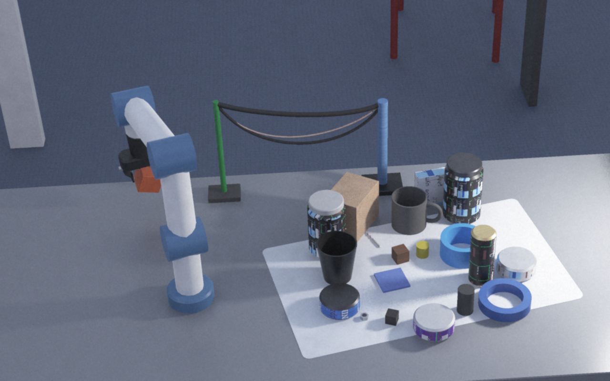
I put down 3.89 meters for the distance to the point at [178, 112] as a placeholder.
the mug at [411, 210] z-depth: 2.63 meters.
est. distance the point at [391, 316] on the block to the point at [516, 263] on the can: 0.31 meters.
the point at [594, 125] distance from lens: 4.07 meters.
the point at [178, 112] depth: 4.23 meters.
